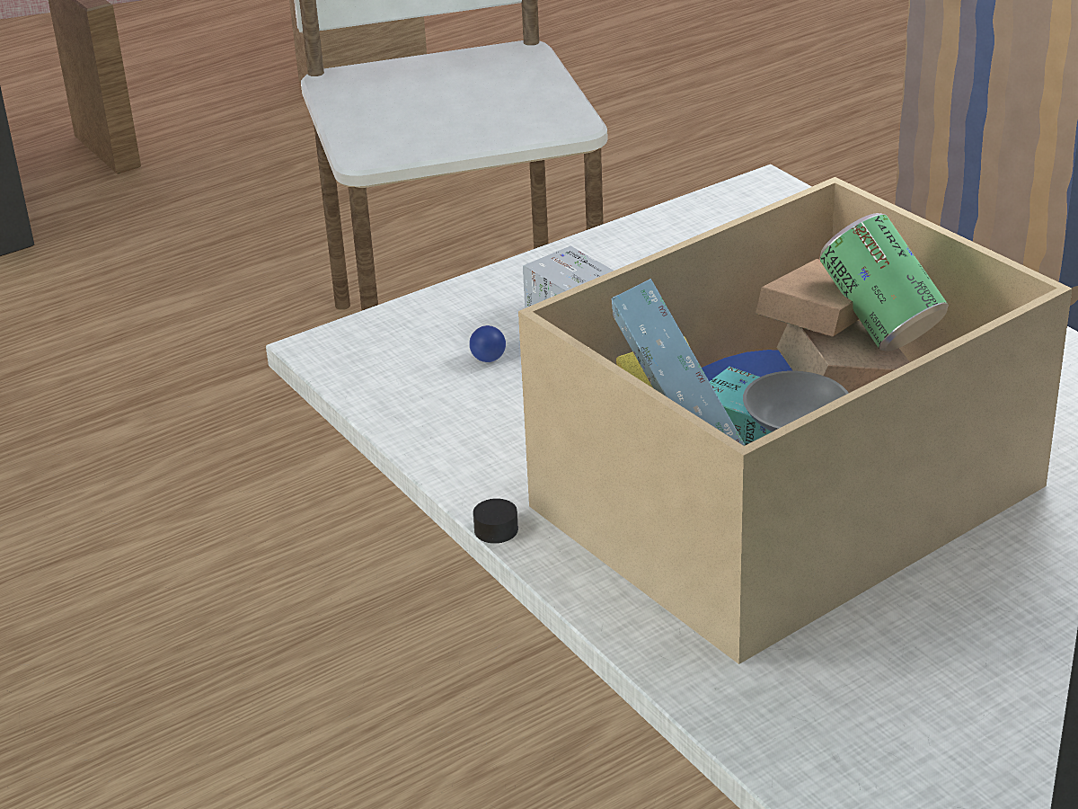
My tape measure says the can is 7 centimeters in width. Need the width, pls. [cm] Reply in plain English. It's 7 centimeters, as stated.
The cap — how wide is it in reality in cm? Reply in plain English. 4 centimeters
